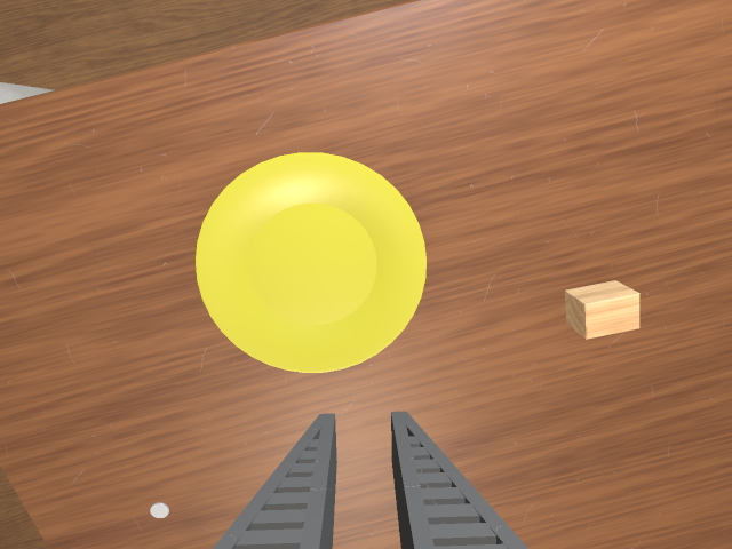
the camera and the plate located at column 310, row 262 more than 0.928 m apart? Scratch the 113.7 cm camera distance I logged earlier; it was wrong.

No.

